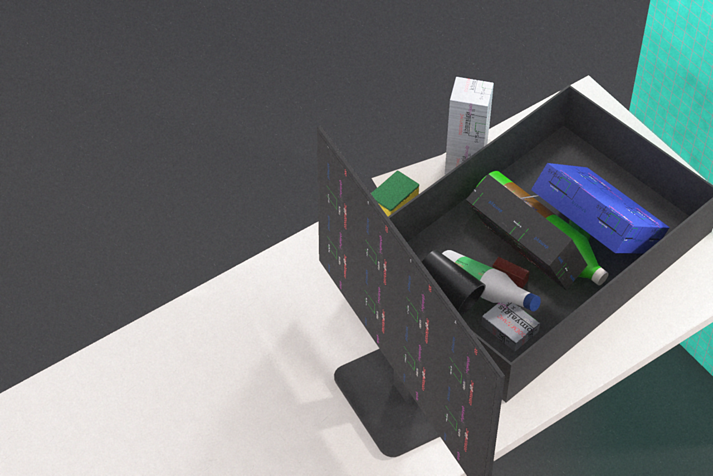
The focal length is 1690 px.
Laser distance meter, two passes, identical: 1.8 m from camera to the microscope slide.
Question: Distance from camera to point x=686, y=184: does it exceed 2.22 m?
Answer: yep

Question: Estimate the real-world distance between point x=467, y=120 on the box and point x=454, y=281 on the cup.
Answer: 0.37 m

